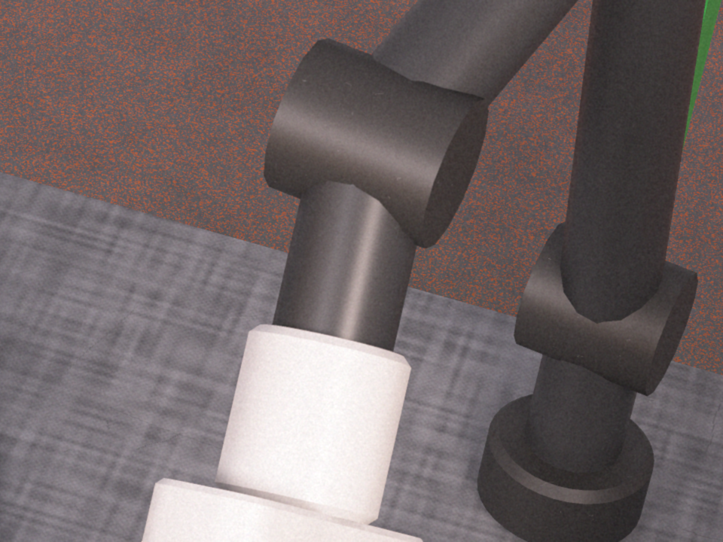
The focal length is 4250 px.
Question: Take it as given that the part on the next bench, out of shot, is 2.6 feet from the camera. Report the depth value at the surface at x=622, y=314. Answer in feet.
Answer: 5.7

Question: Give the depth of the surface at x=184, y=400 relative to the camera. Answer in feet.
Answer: 6.1

